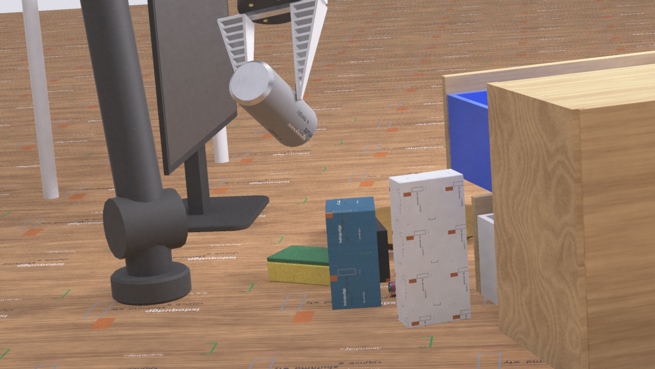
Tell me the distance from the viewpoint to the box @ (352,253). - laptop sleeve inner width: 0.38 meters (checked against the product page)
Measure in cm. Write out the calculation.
Actual span ~ 14.5 cm
Opposite edges: (349, 198), (356, 307)
Apparent span = sqrt((356 - 349)**2 + (307 - 198)**2) = 109 px
Focal length ~ 1570 px
Distance from the camera = focal length * actual span / apparent span = 1570 * 14.5 / 109 = 208.9 cm
